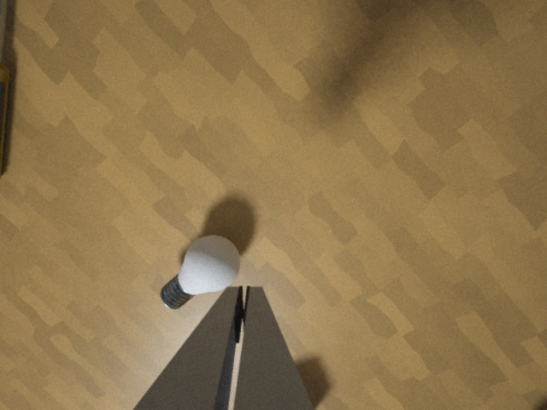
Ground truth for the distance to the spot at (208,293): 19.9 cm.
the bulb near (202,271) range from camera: 15.9 cm
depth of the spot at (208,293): 19.9 cm
